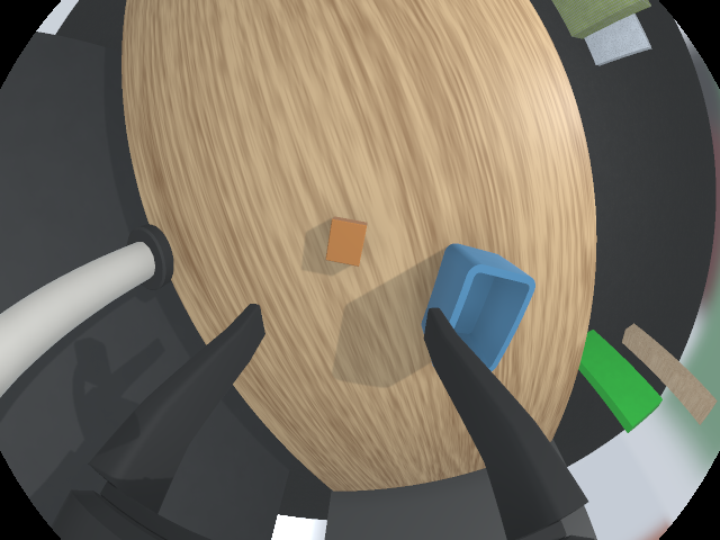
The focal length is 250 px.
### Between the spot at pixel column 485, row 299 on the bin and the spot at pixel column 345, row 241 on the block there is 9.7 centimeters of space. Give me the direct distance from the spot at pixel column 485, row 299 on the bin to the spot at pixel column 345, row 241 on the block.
9.7 centimeters

